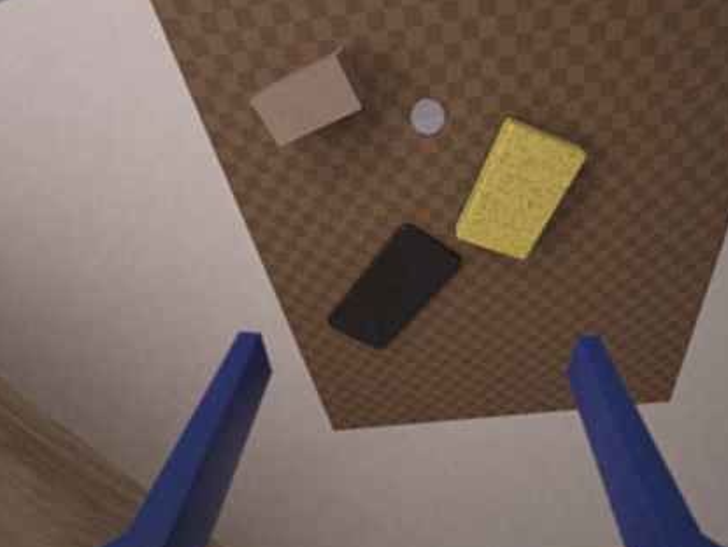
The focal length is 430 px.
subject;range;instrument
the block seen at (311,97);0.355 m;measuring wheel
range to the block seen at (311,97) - 0.355 m
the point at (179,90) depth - 0.416 m
